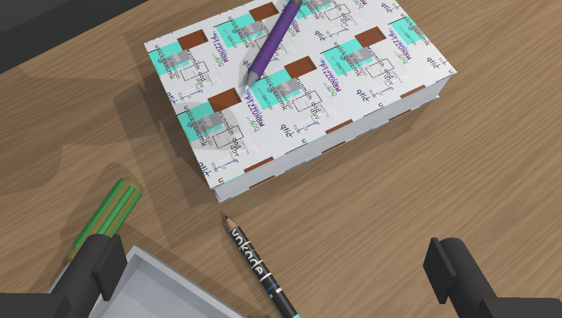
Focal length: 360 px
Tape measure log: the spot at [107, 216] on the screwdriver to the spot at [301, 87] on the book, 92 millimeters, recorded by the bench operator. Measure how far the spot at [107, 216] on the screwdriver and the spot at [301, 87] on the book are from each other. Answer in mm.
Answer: I get 92 millimeters.
